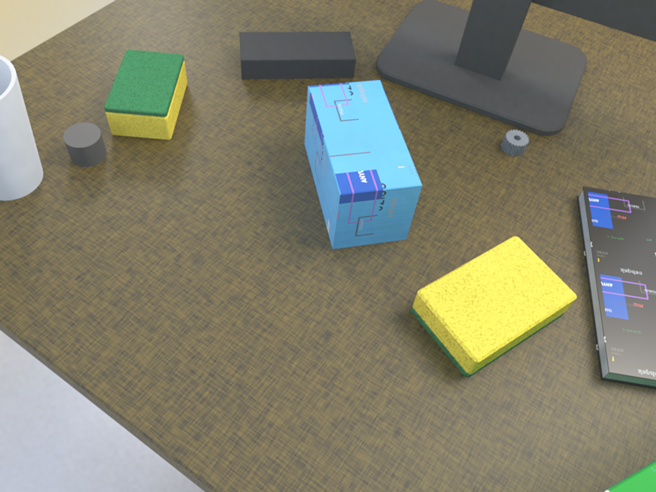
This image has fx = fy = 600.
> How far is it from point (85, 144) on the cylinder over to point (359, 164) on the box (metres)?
around 0.257 m
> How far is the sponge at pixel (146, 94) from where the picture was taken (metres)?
around 0.583 m
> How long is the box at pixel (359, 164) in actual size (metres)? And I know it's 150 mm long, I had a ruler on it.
0.15 m
